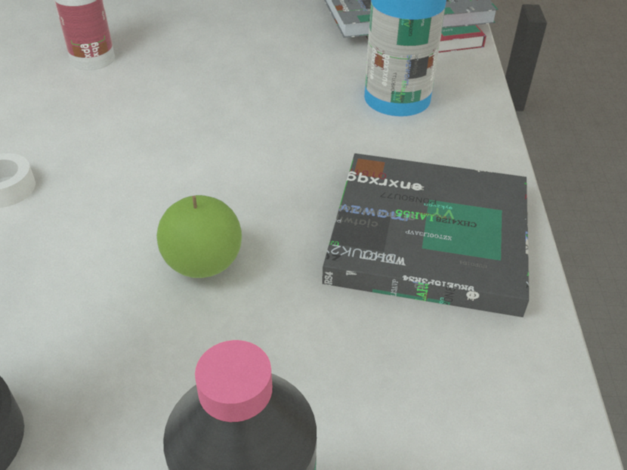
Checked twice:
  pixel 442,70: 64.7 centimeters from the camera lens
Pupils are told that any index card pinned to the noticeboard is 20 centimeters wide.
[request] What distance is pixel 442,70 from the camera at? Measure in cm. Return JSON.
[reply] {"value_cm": 64.7}
